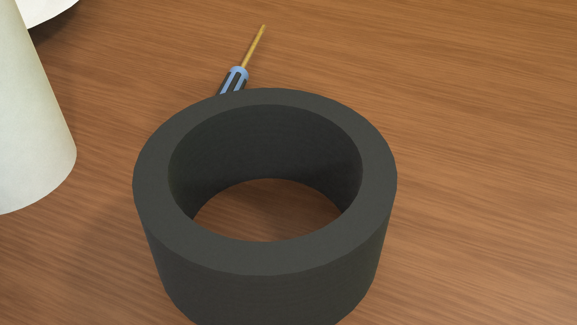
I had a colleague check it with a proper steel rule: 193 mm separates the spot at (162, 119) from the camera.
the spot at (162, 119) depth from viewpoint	193 mm
